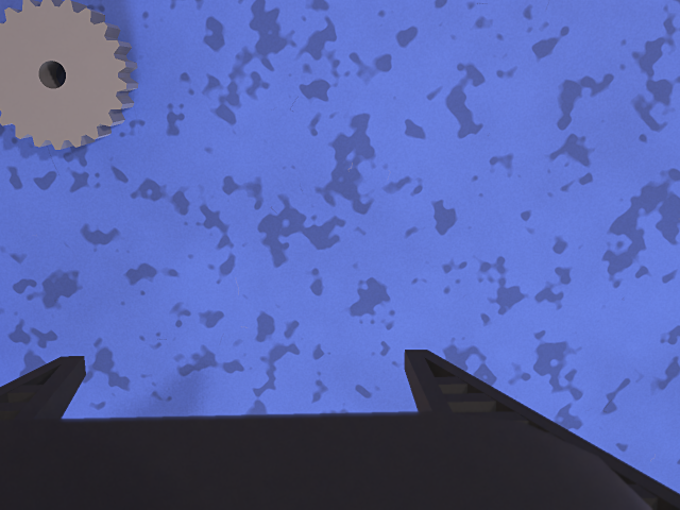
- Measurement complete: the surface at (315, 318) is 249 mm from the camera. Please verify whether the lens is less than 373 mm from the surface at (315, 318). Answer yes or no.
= Yes.
